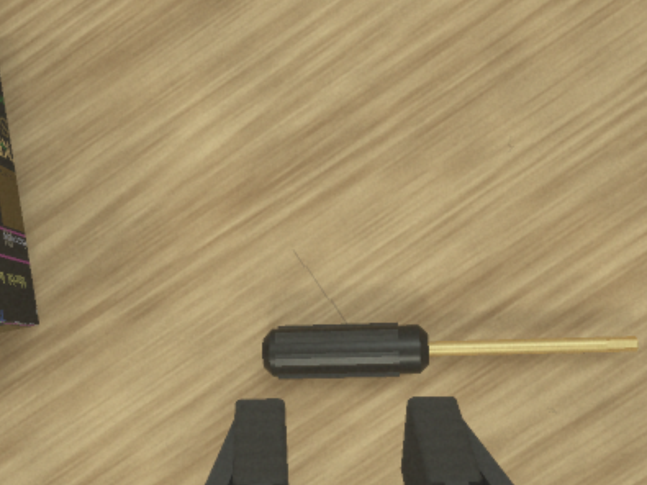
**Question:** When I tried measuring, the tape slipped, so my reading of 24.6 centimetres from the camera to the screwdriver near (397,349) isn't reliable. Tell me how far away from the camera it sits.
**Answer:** ~28.2 centimetres.

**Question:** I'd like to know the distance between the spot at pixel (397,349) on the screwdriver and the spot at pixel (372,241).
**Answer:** ~4.4 centimetres.

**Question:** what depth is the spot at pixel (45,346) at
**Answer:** ~31.1 centimetres.

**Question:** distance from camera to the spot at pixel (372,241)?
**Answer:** ~30.5 centimetres.

